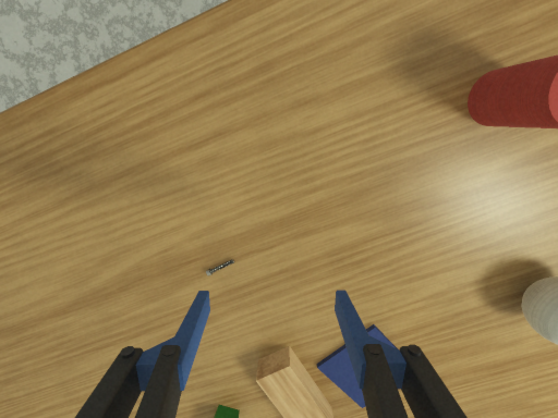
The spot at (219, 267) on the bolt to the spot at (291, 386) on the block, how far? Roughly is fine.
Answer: About 14 centimeters
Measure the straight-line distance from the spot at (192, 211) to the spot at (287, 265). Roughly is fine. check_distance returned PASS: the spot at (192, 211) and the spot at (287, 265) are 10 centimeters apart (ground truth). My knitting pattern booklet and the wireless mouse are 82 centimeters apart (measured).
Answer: 10 centimeters
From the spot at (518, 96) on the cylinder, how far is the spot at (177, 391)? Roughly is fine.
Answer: About 24 centimeters
